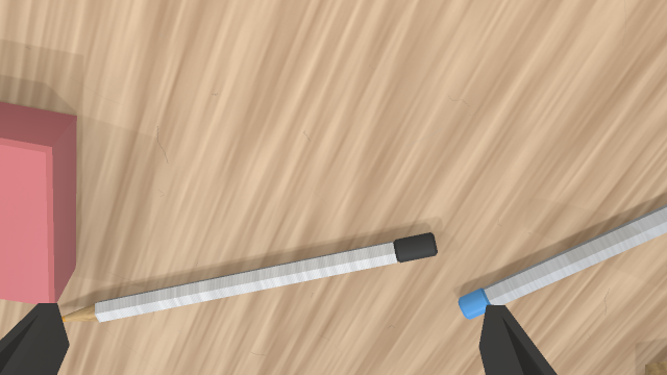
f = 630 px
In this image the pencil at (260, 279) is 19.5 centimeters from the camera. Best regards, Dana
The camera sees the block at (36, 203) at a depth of 16.3 centimeters.
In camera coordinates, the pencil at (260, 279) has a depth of 19.5 centimeters.
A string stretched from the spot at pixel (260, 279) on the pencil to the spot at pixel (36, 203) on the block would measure 6.7 centimeters.
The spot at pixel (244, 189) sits 18.5 centimeters from the camera.
